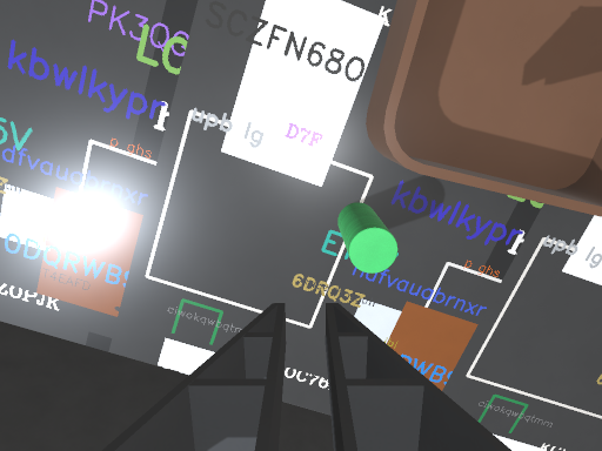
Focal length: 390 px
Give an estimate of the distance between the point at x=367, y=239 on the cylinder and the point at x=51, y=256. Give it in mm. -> approximately 293 mm
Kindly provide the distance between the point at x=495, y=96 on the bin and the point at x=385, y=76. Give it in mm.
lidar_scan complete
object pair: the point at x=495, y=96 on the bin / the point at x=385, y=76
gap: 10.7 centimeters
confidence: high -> 107 mm
